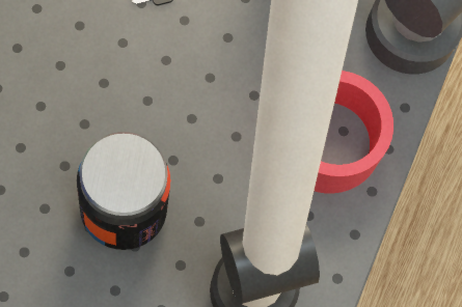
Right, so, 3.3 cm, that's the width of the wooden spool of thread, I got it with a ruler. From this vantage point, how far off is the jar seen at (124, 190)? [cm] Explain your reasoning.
True size ≈ 7.2 cm
Edge pixels: (78, 190), (168, 190)
Apparent size = 168 - 78 = 90 px
Focal length ≈ 1150 px
Distance from the camera = focal length × true size / apparent size = 1150 × 7.2 / 90 = 92.0 cm
